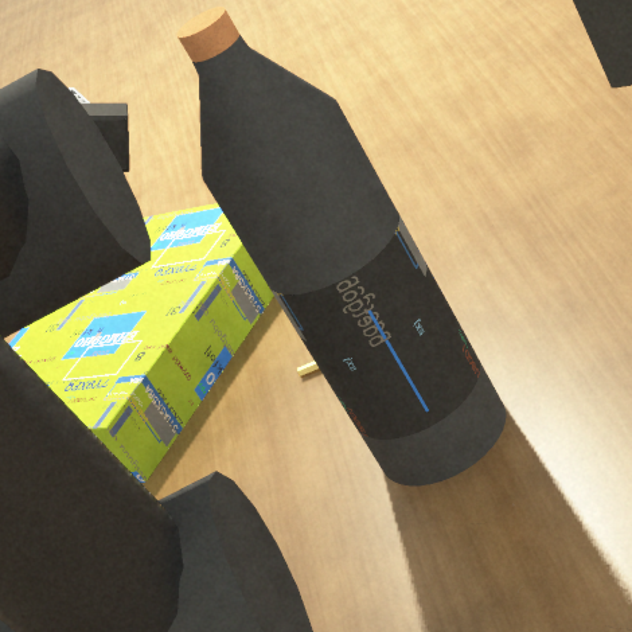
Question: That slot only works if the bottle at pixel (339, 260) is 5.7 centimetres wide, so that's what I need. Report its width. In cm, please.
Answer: 8.6 centimetres

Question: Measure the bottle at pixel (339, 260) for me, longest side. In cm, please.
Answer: 31.6 centimetres

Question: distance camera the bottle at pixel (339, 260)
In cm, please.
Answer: 81.9 centimetres

